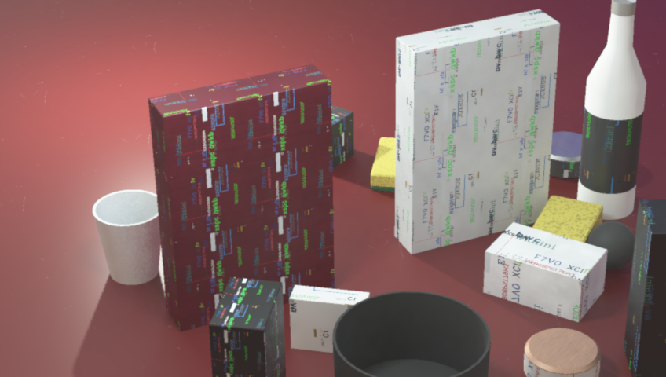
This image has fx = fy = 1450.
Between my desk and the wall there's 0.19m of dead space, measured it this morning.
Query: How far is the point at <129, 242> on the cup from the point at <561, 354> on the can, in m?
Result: 0.54
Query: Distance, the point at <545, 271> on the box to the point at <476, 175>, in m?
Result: 0.19
